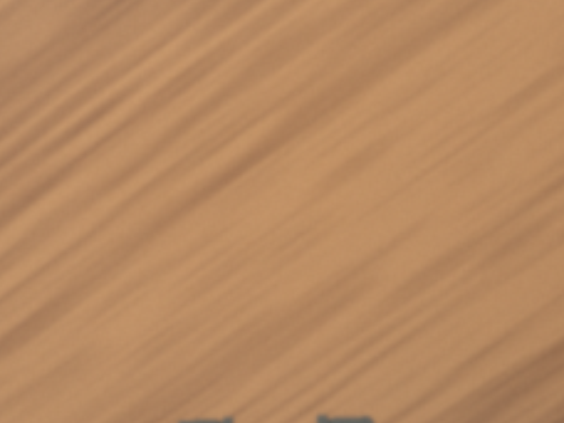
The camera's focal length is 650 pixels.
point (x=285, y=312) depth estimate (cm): 21
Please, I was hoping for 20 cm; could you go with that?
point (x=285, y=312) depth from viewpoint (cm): 21
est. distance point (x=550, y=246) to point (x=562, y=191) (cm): 2
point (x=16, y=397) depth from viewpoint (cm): 21
